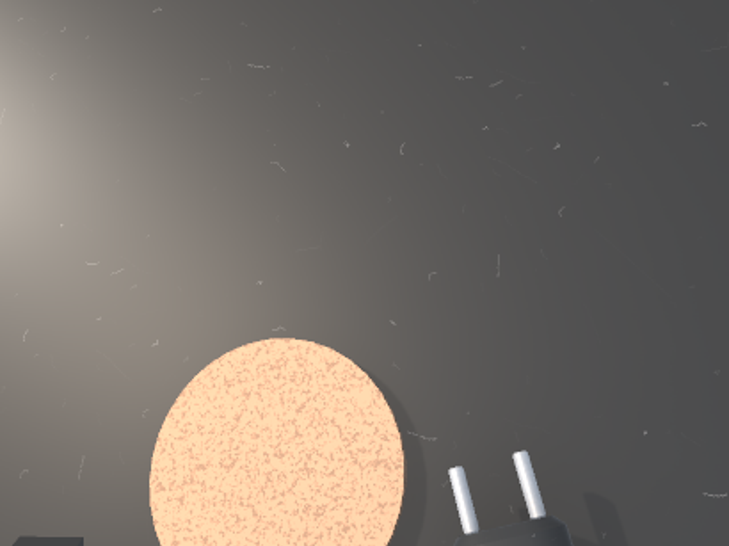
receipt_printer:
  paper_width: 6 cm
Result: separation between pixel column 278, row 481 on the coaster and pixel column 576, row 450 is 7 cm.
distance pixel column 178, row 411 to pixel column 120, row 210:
7 cm.
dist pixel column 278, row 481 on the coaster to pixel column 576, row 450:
7 cm.
